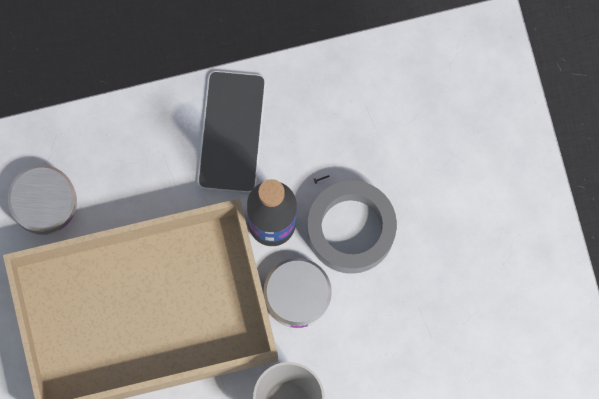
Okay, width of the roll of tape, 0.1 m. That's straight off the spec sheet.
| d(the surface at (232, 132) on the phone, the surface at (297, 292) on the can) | 0.2 m |
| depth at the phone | 2.5 m |
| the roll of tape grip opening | 0.1 m |
